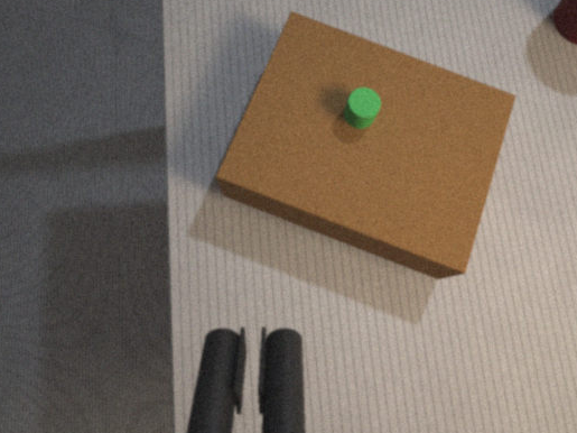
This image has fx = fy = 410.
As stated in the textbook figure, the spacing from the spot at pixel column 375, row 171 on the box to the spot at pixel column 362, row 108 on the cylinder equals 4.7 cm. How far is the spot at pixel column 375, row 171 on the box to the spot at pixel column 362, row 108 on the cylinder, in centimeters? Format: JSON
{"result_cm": 4.7}

